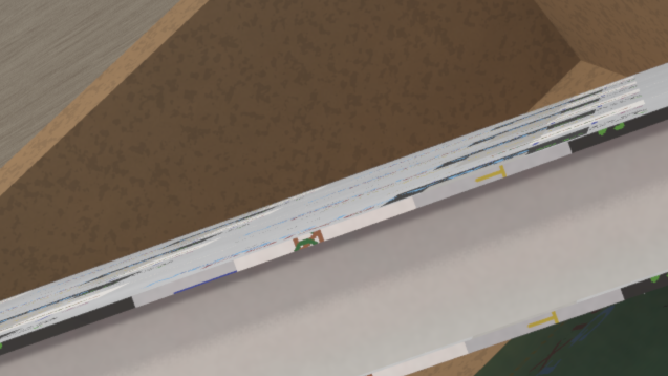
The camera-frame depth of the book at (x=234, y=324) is 19.3 cm.
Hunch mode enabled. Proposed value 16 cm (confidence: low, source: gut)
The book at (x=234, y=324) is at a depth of 19.3 cm.
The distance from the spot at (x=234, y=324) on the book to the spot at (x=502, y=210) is 2.4 cm.
